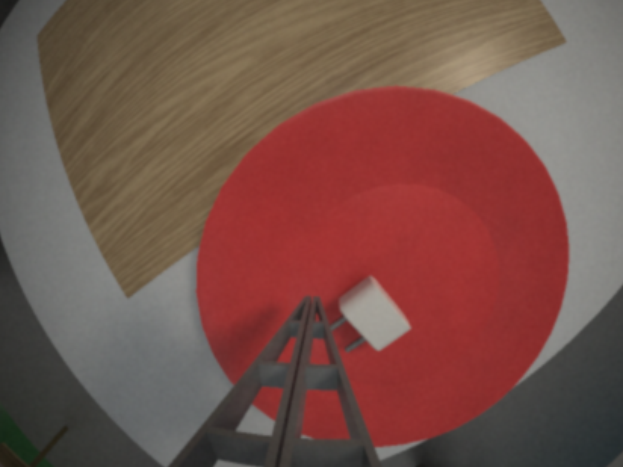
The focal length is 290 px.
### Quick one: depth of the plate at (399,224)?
about 0.163 m

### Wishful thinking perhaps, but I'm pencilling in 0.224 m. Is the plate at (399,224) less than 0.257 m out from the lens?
yep

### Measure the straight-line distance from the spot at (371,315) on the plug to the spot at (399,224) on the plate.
about 0.056 m

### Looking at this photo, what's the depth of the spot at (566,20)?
about 0.125 m

